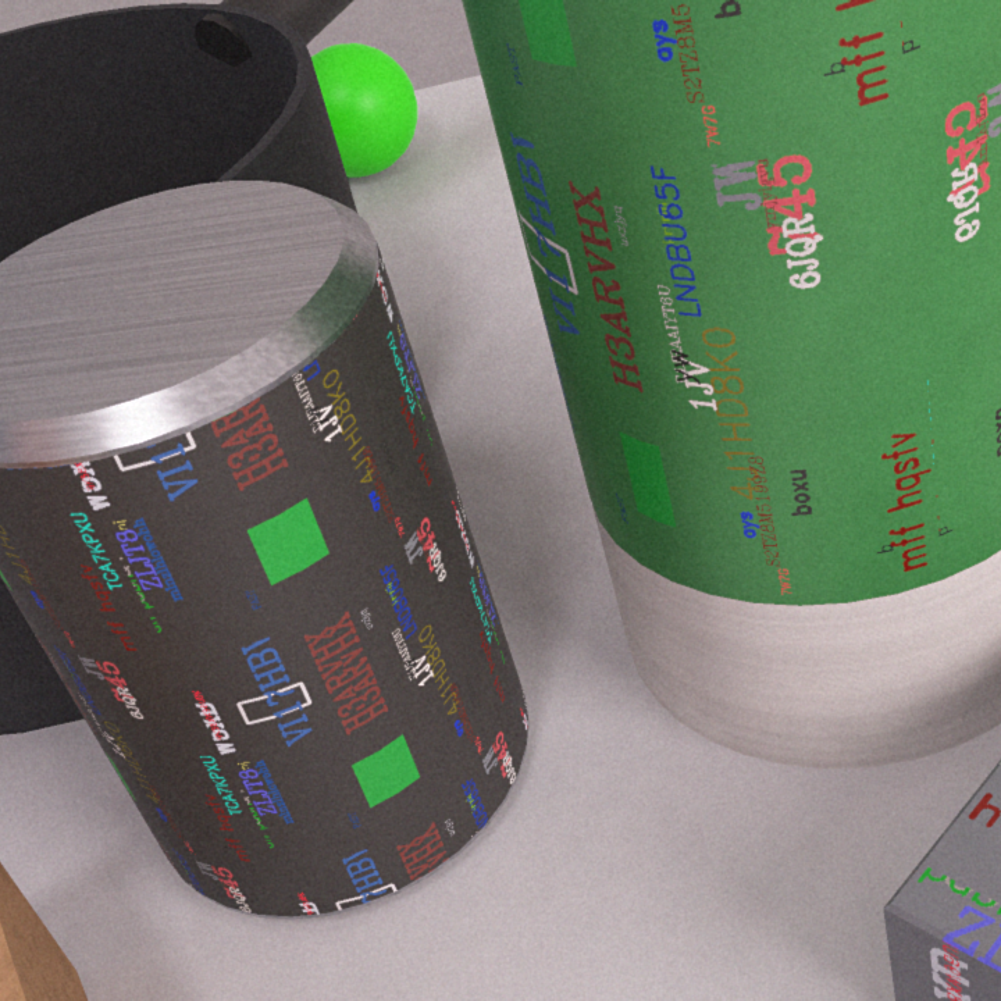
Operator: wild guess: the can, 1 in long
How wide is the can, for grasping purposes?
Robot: 3 in.
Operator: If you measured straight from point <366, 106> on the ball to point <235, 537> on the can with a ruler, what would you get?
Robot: 12 in.
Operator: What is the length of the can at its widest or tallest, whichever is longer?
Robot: 5 in.
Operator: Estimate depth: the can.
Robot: 8 in.
